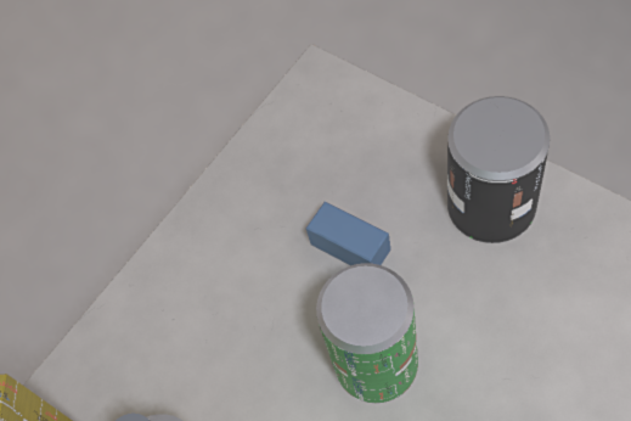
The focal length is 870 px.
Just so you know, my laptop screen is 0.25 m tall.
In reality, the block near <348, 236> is 0.038 m wide.
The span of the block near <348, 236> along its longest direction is 0.068 m.
